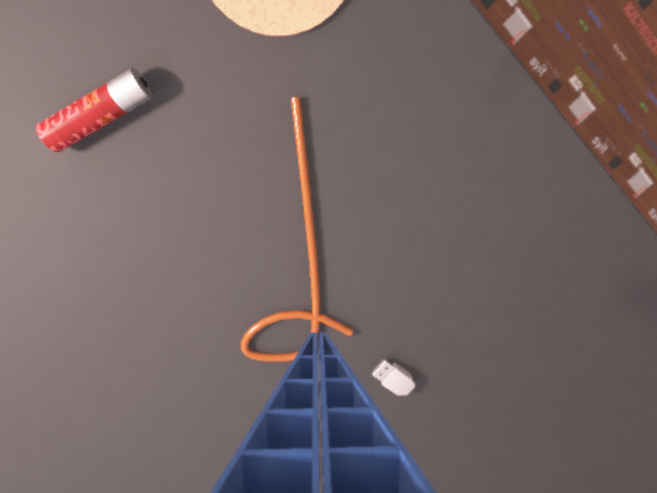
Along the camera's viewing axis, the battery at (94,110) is 9.8 inches out.
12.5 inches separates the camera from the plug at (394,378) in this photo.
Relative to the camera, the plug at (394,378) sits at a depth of 12.5 inches.
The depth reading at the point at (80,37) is 10.1 inches.
